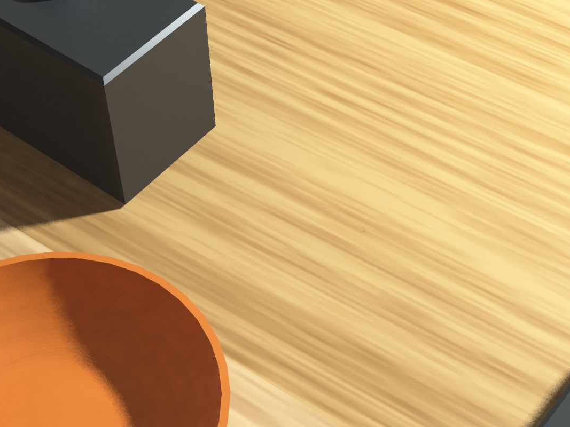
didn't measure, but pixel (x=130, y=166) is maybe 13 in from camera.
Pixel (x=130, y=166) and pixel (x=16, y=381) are 4.1 in apart.
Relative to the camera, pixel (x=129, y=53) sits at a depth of 19 in.
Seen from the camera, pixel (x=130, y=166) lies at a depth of 20.2 in.
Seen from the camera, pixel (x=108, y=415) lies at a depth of 17.9 in.
